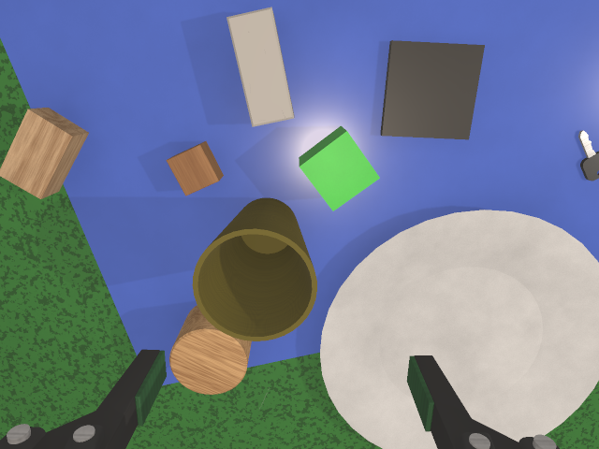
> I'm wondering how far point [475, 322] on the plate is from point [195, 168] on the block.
The vector from point [195, 168] on the block to point [475, 322] on the plate has a length of 10.3 inches.
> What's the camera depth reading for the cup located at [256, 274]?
The cup located at [256, 274] has a depth from the camera of 11.9 inches.
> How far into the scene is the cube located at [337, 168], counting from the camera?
The cube located at [337, 168] has a depth from the camera of 10.9 inches.
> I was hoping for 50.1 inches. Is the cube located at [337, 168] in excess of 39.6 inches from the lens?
no
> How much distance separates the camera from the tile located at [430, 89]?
Seen from the camera, the tile located at [430, 89] lies at a depth of 11.5 inches.
